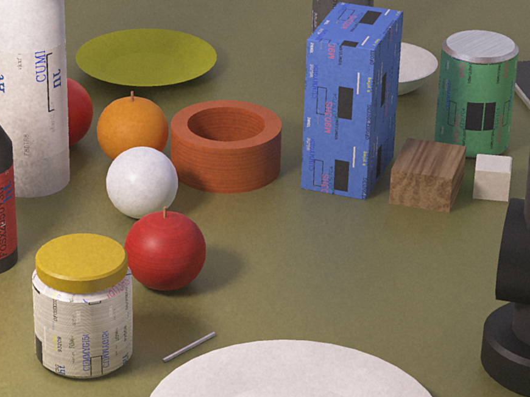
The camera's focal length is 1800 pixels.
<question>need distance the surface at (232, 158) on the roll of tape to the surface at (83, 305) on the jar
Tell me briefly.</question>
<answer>0.35 metres</answer>
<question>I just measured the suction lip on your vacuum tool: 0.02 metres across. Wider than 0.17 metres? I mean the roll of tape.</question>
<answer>no</answer>
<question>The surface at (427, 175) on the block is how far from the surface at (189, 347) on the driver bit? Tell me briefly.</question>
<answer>That's roughly 0.33 metres.</answer>
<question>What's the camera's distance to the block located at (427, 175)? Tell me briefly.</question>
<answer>The block located at (427, 175) sits about 1.68 metres away.</answer>
